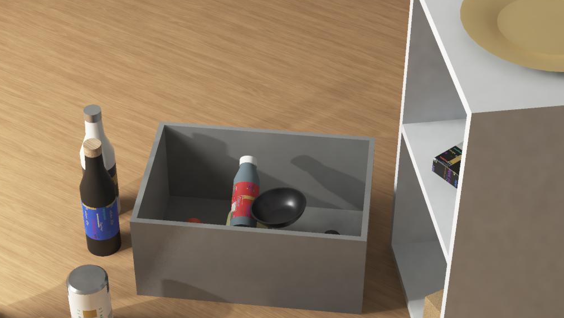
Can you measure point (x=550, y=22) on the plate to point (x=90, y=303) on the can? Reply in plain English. Approximately 0.82 meters.
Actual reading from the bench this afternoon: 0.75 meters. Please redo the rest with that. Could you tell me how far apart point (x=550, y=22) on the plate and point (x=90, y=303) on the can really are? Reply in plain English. I get 0.75 meters.
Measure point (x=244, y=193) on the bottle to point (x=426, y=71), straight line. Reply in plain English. Straight line: 0.34 meters.
